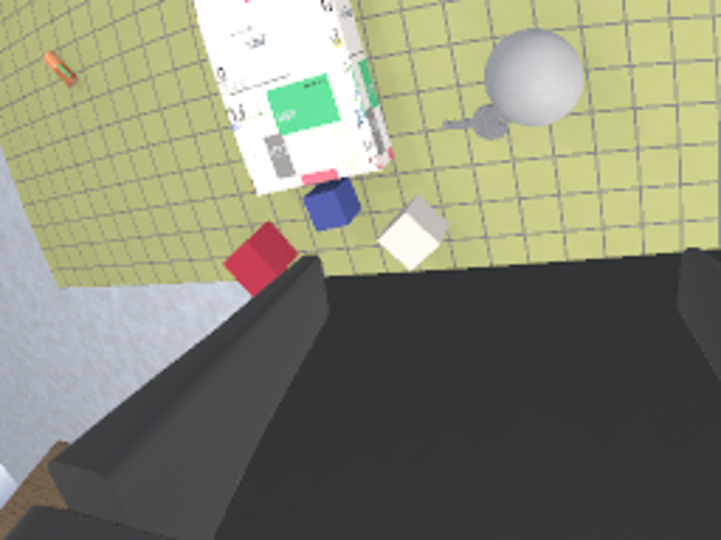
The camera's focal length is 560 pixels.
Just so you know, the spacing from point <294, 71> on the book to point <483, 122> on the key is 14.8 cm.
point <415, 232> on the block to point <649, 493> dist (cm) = 41.7
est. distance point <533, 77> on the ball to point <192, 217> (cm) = 37.4
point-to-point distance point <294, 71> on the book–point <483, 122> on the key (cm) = 14.8
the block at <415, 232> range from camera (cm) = 42.7
